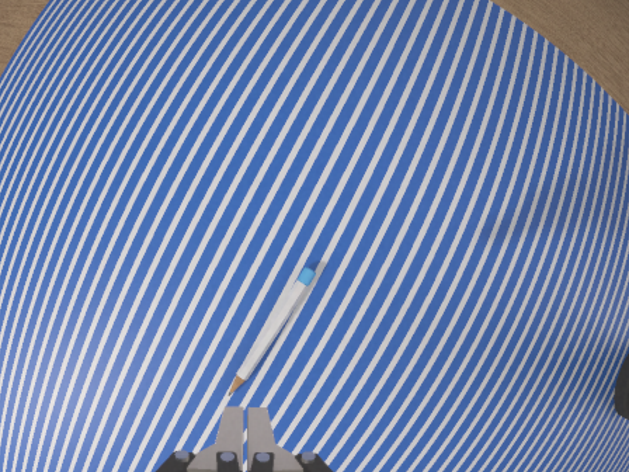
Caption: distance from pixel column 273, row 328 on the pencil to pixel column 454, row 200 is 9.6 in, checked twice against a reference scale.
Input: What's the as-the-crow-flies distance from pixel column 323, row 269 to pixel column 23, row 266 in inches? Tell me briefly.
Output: Straight line: 15.4 in.
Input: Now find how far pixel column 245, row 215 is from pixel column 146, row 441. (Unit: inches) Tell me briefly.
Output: I get 11.9 in.
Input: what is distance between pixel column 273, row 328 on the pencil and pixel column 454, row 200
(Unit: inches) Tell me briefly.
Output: It's 9.6 in.
